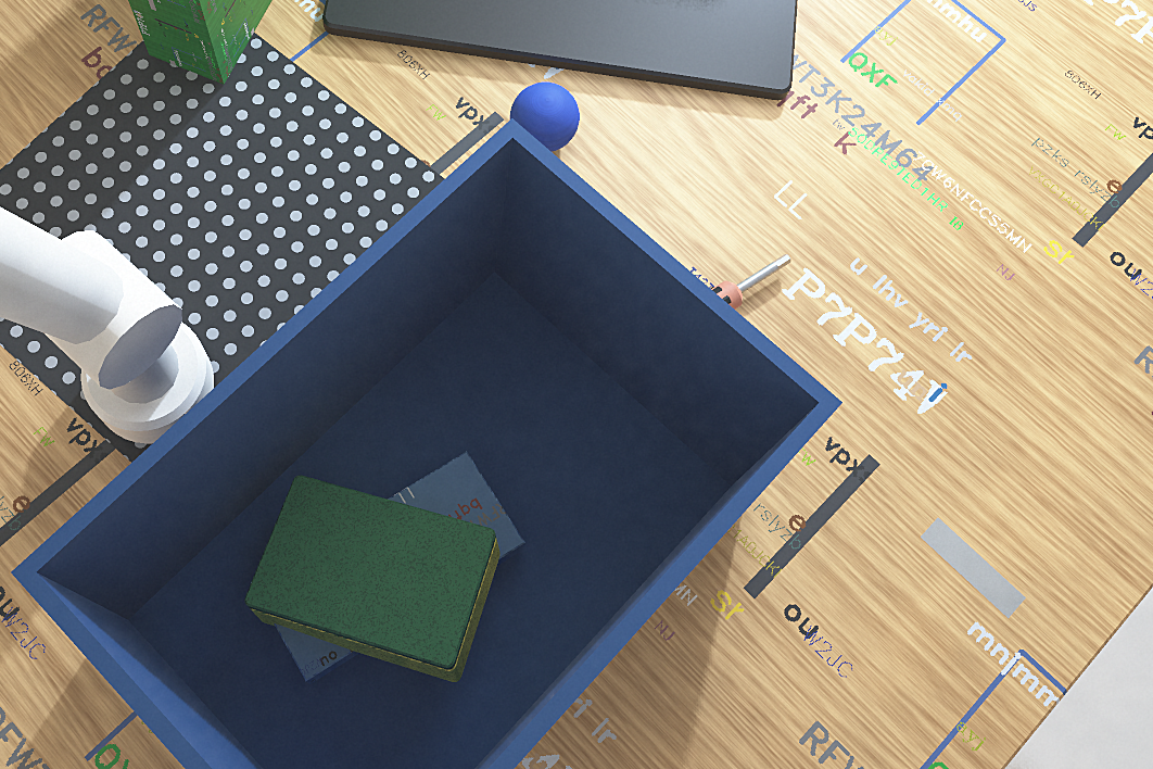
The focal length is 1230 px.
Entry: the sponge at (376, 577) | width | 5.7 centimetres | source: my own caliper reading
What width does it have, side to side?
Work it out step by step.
Physical span ≈ 5.7 cm (given)
Answer: 5.7 cm
